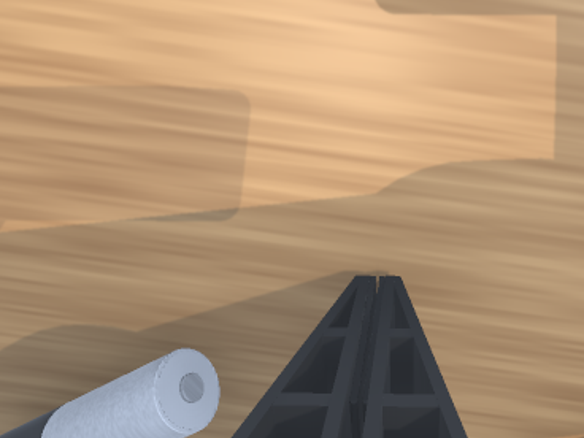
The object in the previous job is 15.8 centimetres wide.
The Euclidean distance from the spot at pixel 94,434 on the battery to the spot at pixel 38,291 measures 4 centimetres.
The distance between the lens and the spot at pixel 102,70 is 11.1 centimetres.
